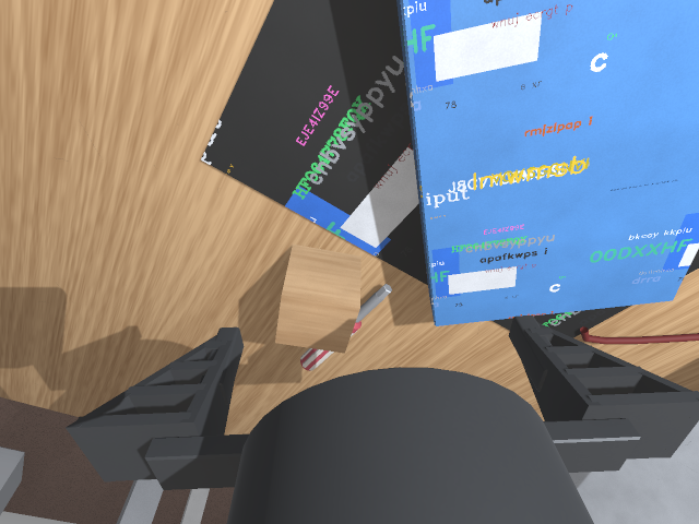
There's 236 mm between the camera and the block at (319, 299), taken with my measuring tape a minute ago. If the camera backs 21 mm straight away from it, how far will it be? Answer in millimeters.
257 mm
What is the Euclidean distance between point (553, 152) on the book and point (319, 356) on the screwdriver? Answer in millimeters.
232 mm
